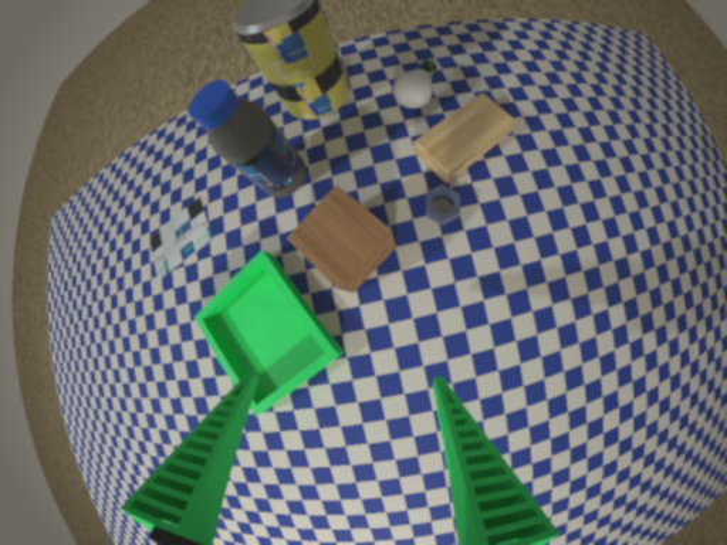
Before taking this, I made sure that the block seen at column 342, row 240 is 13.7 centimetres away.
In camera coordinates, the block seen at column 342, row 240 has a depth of 13.7 centimetres.
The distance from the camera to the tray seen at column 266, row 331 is 17.4 centimetres.
